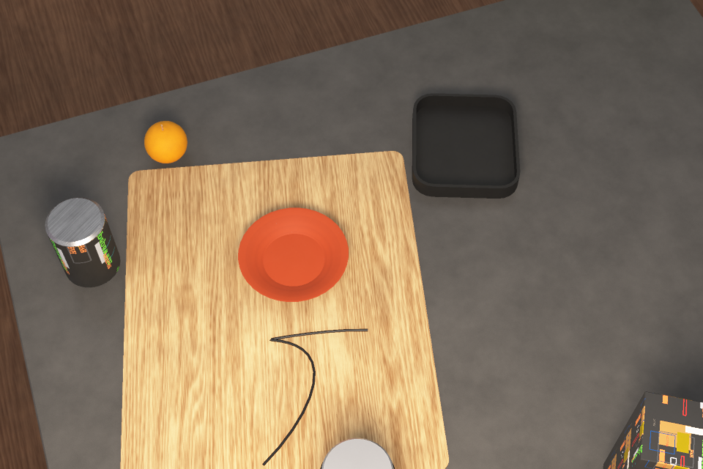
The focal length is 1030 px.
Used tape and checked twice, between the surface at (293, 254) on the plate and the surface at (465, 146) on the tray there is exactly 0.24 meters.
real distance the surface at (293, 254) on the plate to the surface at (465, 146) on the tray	0.24 meters
